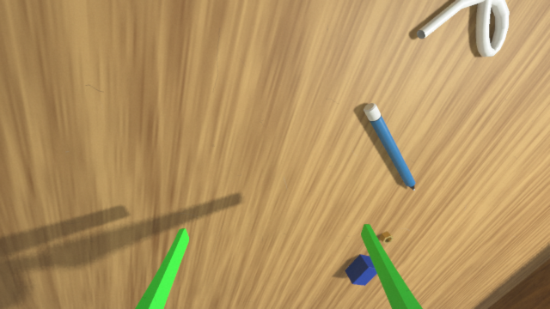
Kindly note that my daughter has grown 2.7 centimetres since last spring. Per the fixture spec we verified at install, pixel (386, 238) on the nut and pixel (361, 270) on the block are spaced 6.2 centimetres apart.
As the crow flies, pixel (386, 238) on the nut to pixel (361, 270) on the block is 6.2 centimetres.
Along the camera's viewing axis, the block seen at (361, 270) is 30 centimetres out.
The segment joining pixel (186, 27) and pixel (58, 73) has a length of 8.8 centimetres.
